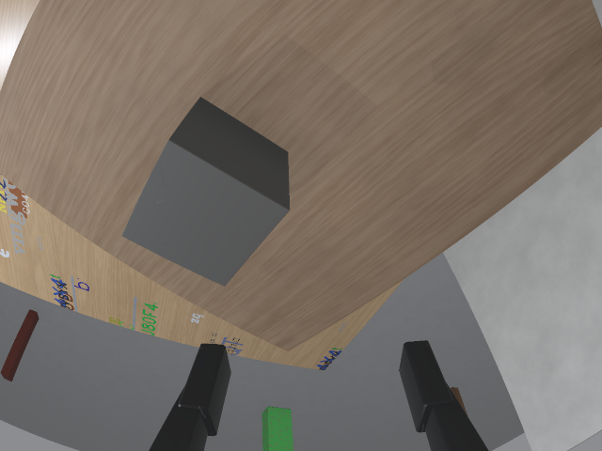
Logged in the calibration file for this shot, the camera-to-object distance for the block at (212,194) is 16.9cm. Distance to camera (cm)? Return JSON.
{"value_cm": 16.9}
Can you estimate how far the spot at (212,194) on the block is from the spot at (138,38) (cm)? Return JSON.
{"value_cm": 11.6}
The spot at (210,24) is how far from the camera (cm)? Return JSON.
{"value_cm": 17.8}
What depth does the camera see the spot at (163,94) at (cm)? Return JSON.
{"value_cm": 20.2}
